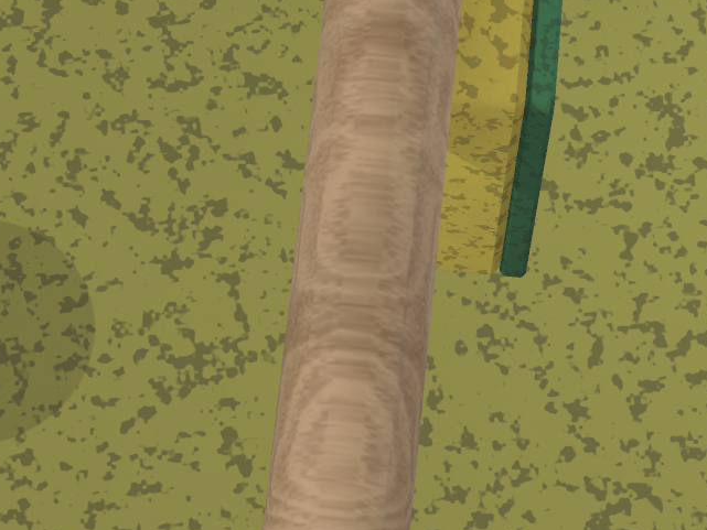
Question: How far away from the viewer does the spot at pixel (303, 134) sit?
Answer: 42.1 in.

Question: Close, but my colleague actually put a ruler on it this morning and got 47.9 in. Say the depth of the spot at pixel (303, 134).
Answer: 47.9 in.

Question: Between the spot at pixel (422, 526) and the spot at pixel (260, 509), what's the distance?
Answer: 2.4 in.

